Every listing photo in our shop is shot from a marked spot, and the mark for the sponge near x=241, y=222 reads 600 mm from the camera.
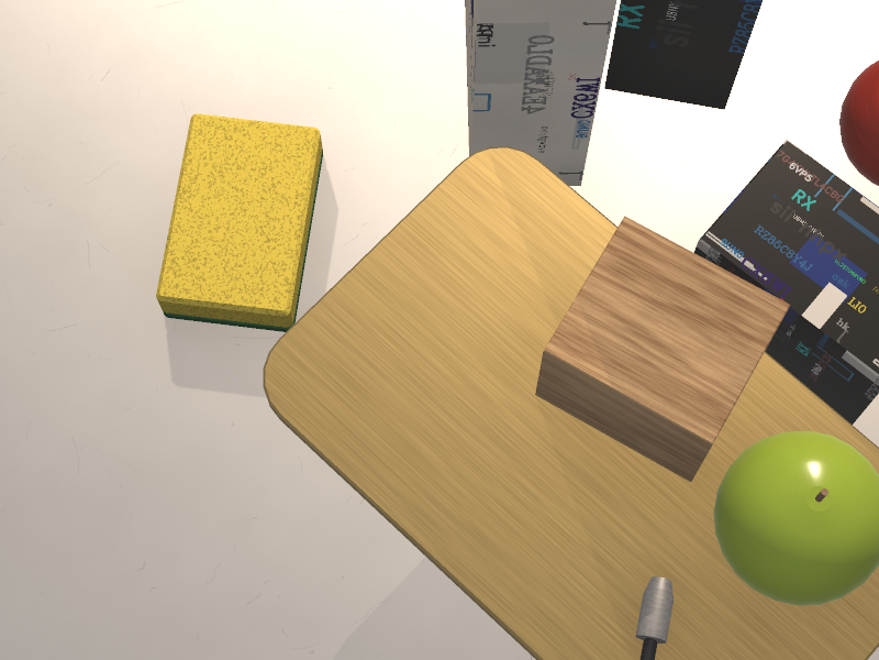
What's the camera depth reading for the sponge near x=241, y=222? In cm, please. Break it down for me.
Distance = 60.0 cm (your figure)
There's nothing to calculate: the depth is 60.0 cm.
